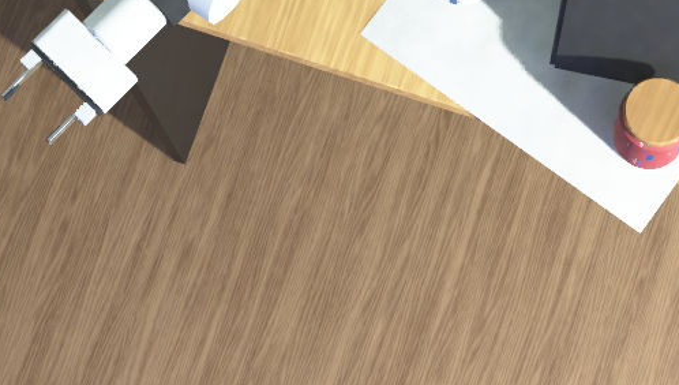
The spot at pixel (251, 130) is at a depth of 3.34 m.
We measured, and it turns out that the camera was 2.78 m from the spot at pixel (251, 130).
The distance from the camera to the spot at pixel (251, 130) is 2.78 m.
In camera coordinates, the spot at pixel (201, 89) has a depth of 2.72 m.
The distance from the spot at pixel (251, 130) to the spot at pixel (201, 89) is 0.11 m.
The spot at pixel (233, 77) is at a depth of 2.8 m.
